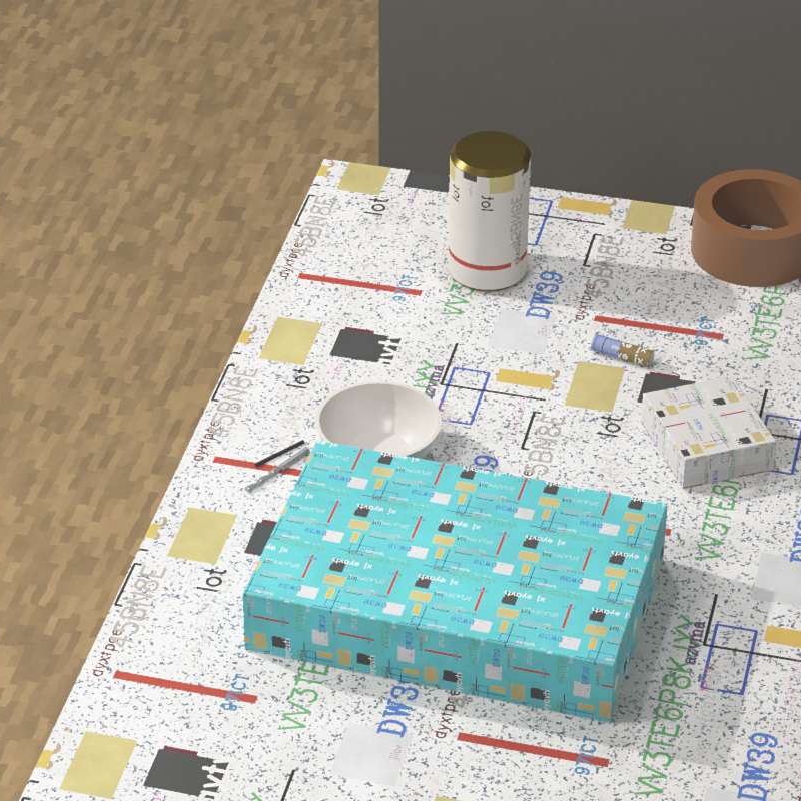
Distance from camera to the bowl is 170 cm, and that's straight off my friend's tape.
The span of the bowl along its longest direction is 7 cm.
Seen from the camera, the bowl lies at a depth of 170 cm.
